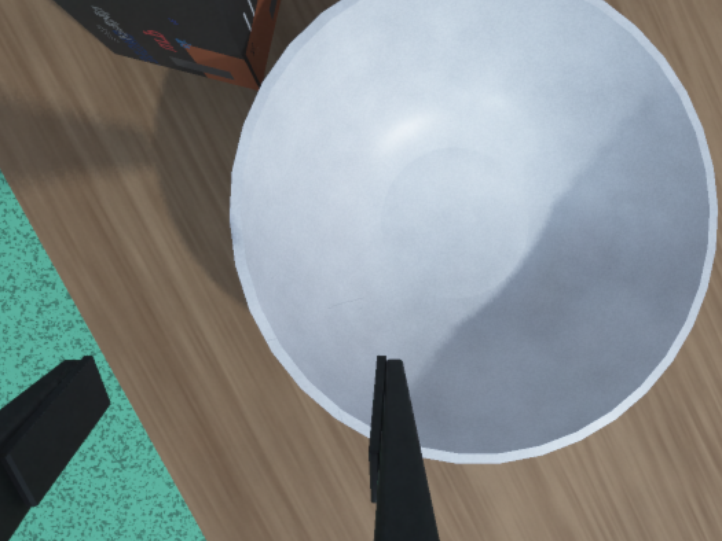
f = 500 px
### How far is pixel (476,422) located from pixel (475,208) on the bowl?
About 8.3 centimetres

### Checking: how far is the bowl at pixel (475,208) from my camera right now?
About 19.7 centimetres

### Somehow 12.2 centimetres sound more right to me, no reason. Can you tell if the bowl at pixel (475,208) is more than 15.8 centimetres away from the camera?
Yes

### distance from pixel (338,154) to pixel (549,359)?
About 11 centimetres

